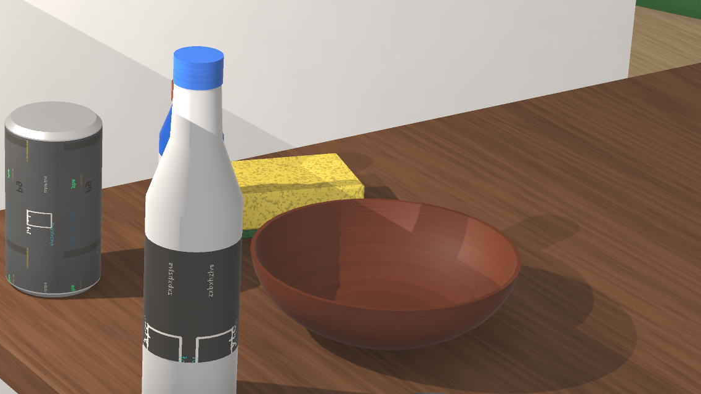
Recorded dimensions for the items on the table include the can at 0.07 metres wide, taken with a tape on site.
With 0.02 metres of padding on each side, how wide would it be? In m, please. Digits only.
0.11
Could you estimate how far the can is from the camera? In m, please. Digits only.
1.74
